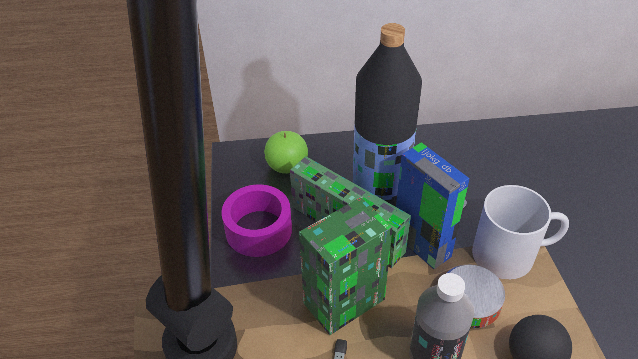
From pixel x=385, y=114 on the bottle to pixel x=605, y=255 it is 39.8 centimeters.
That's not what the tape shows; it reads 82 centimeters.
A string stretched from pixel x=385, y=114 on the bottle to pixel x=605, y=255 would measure 82 centimeters.
